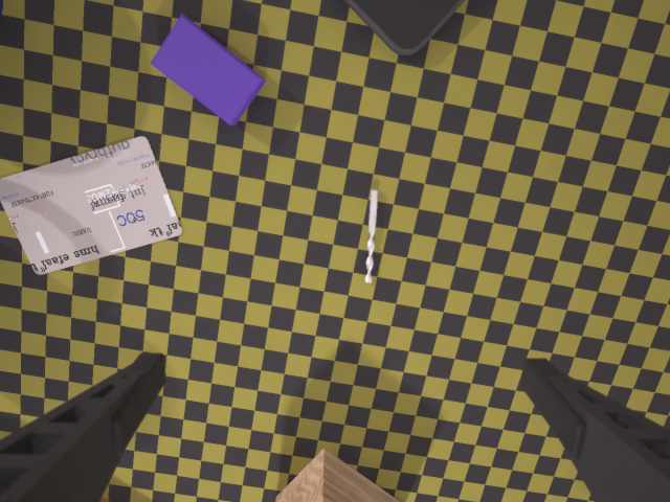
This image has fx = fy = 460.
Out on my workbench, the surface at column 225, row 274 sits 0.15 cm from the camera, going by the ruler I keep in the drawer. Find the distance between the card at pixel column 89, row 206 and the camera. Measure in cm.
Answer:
The card at pixel column 89, row 206 sits about 24.5 cm away.
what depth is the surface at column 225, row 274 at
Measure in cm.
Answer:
I think there's been a mix-up: it looks like 25.7 cm, not 0.15 cm.
